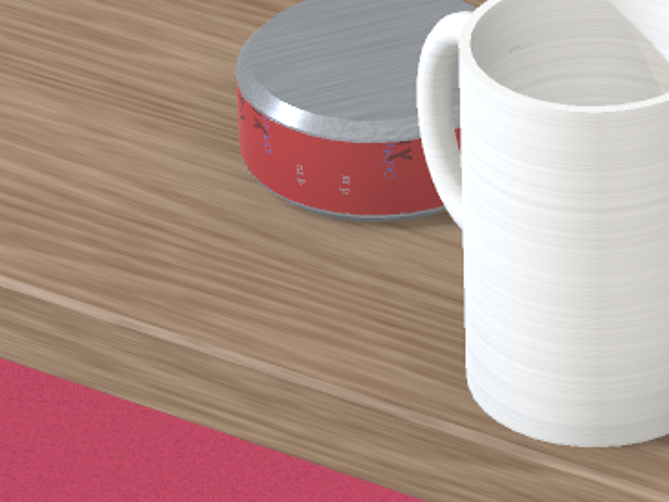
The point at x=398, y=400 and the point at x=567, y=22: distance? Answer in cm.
11.5 centimetres
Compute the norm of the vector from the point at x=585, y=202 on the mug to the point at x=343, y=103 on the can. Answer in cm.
14.7 centimetres
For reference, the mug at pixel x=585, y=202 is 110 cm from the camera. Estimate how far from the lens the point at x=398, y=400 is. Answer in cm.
116.1 centimetres
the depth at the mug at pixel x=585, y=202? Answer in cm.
110 centimetres
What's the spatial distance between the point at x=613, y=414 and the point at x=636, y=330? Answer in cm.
2.6 centimetres
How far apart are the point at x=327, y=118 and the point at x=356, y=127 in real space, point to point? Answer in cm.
0.9 centimetres
